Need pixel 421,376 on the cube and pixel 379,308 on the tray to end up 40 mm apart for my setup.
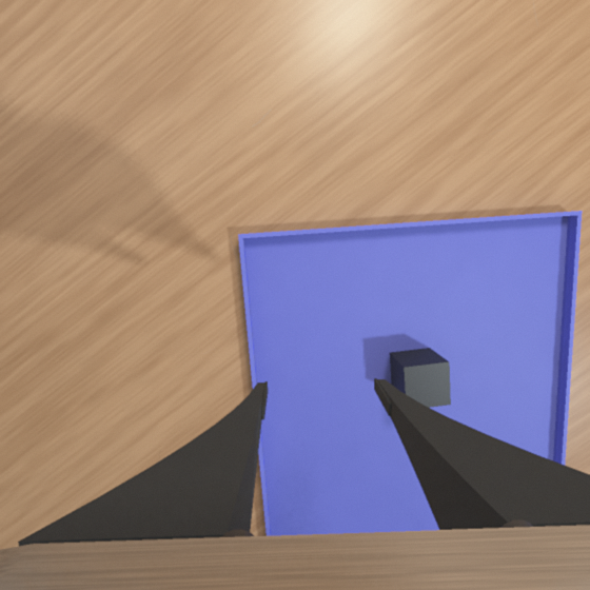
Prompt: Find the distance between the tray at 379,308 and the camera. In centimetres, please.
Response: 21.6 cm

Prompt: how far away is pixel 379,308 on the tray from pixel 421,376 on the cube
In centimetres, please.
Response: 4.6 cm

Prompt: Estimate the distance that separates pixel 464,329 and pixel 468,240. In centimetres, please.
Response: 5.5 cm

